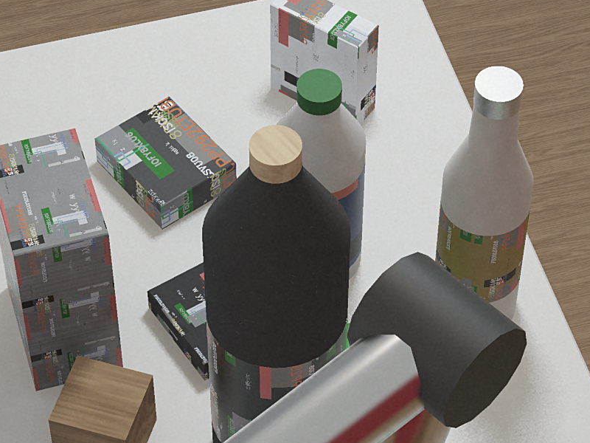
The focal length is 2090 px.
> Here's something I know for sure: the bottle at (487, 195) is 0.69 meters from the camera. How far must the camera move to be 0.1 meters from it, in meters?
That comes to 0.59 meters.
